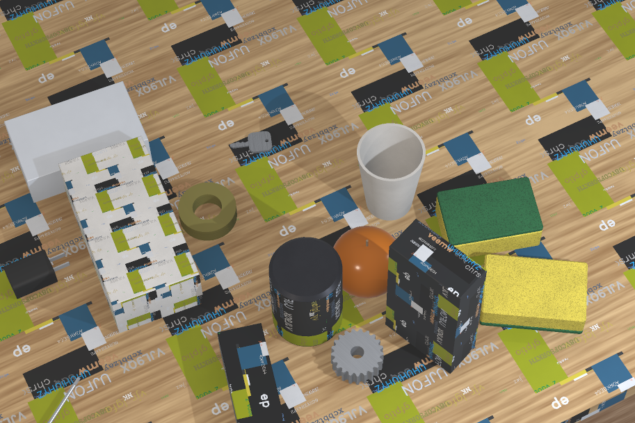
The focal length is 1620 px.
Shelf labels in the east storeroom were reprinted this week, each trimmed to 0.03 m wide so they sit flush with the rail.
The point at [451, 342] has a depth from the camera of 1.61 m.
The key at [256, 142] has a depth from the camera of 1.82 m.
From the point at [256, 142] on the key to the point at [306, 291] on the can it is 0.27 m.
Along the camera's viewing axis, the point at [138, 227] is 1.69 m out.
